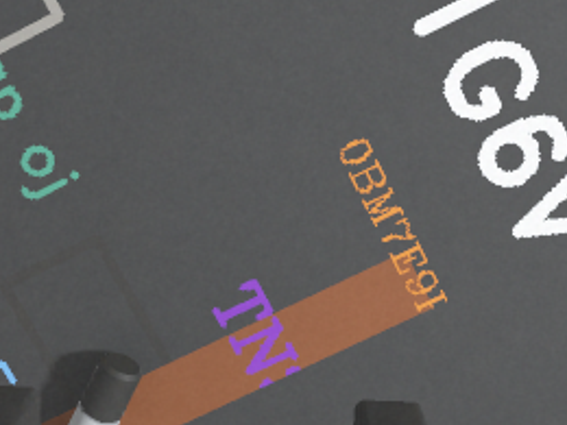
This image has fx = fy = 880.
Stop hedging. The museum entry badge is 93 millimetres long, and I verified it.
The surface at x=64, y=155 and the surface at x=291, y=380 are 75 millimetres apart.
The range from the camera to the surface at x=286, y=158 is 200 millimetres.
